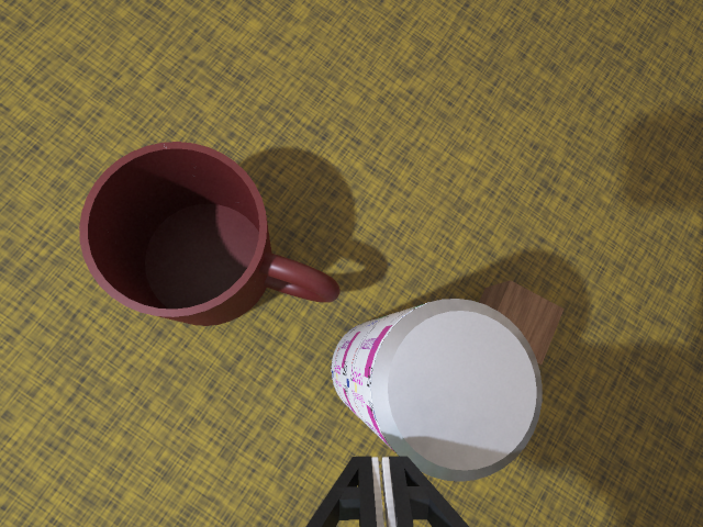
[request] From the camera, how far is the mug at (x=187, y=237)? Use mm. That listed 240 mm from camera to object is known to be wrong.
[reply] 264 mm.
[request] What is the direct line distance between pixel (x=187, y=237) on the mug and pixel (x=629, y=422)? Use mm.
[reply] 278 mm.
